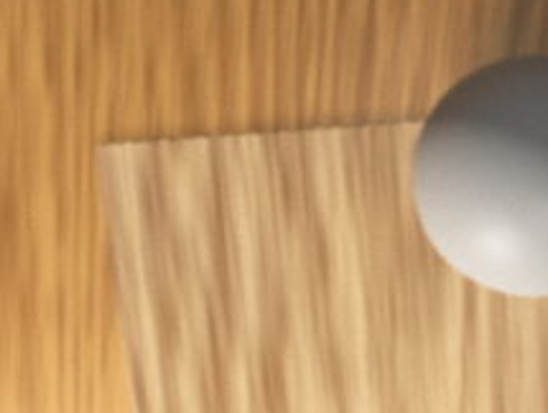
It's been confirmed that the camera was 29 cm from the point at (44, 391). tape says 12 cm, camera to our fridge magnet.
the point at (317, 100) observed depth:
25.9 cm
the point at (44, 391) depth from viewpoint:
29 cm
